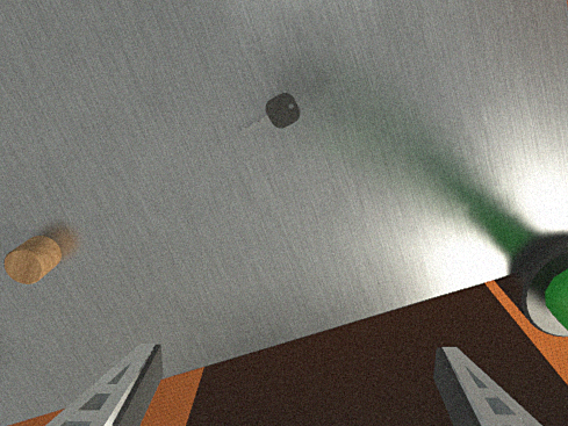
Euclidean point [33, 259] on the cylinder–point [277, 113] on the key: 229 mm
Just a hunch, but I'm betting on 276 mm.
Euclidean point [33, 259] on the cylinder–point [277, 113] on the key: 229 mm
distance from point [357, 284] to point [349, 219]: 63 mm
